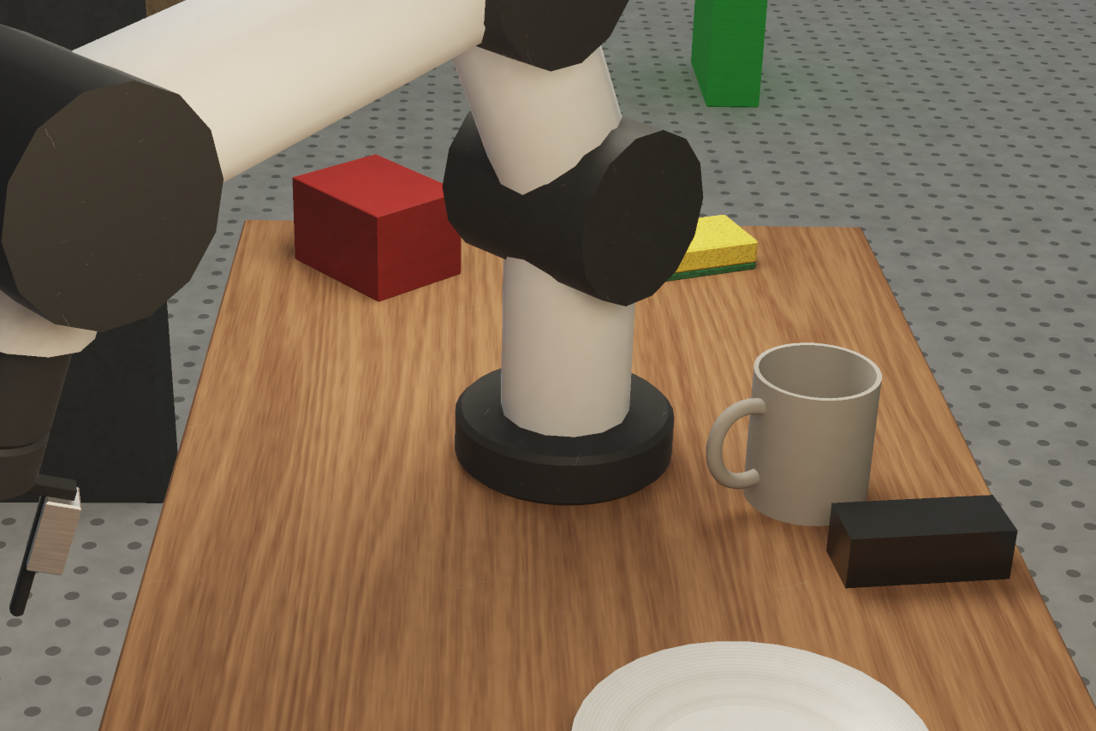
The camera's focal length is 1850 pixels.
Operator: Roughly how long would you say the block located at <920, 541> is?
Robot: close to 111 millimeters
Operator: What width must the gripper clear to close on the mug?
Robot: 101 millimeters or so.
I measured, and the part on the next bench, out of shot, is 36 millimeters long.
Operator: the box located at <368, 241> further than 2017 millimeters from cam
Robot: No
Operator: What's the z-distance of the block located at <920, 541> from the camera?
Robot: Depth: 1077 millimeters.
